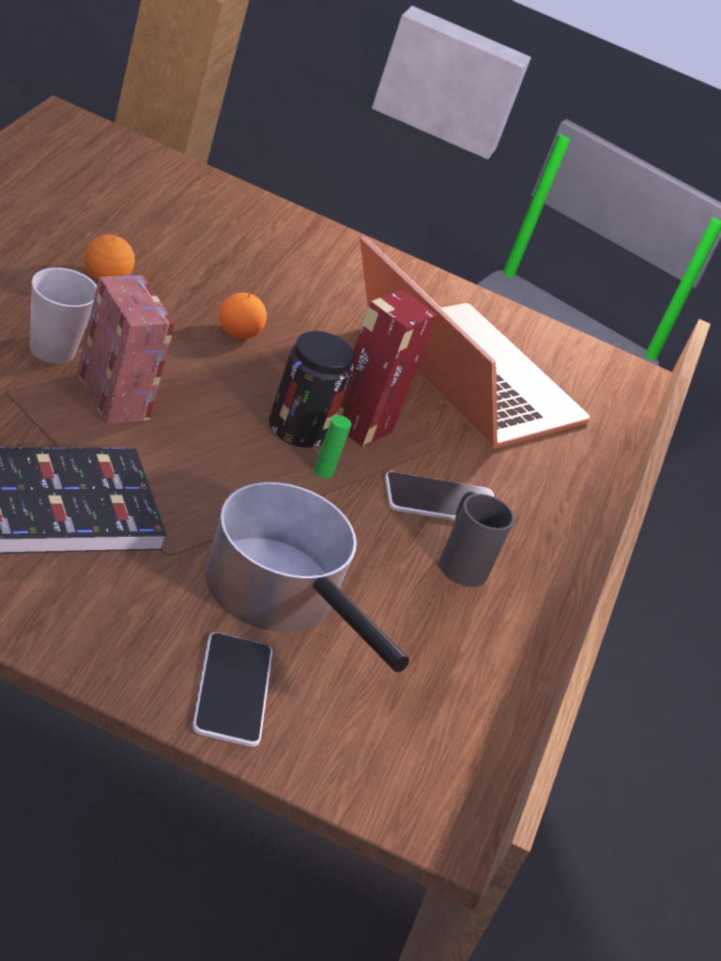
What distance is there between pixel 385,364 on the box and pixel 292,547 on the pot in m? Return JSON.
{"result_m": 0.3}
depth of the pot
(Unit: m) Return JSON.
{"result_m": 2.07}
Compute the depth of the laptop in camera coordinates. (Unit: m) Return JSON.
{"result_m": 2.27}
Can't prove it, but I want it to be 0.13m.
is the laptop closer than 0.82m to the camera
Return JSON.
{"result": false}
